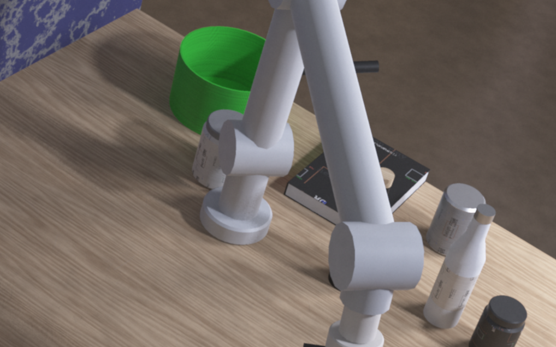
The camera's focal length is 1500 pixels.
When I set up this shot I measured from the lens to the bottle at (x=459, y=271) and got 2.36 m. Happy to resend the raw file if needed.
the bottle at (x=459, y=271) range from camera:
2.36 m.
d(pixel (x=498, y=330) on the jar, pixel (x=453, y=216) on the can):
0.26 m.
